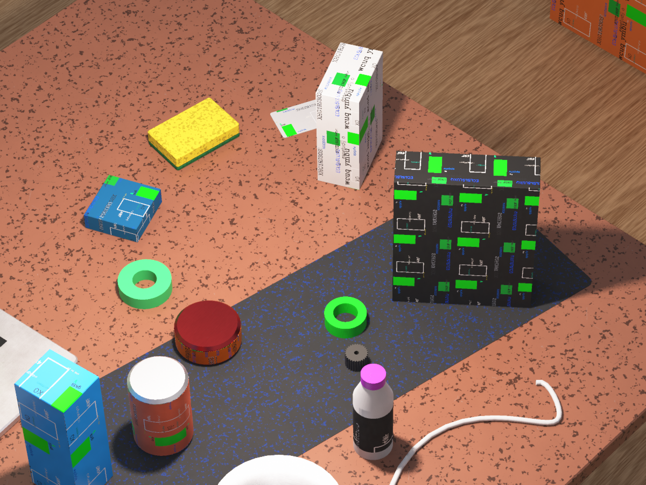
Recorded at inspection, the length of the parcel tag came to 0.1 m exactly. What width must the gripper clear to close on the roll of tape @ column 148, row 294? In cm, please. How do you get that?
Depth ≈ 284.7 cm
Endpoints: (118, 284), (171, 284)
Size in pixels = 171 − 118 = 53 px
Focal length ≈ 2190 px
Physical size = depth × size in pixels / focal length = 284.7 × 53 / 2190 = 6.9 cm
